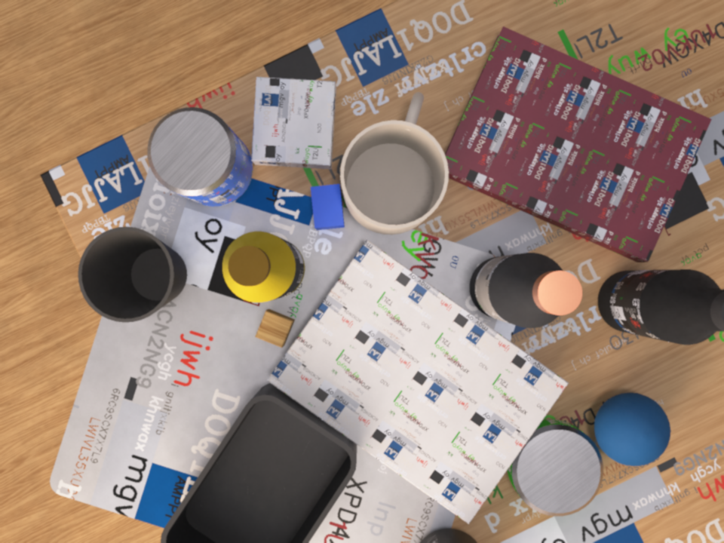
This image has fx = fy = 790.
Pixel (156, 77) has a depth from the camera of 1422 millimetres.
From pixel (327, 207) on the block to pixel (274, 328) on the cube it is 123 millimetres.
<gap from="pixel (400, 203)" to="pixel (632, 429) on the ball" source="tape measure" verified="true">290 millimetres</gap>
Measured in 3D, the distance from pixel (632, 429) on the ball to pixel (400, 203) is 290 millimetres.
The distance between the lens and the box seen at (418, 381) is 697 millimetres.
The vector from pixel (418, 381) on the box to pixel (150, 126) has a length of 349 millimetres.
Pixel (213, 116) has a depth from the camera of 647 millimetres.
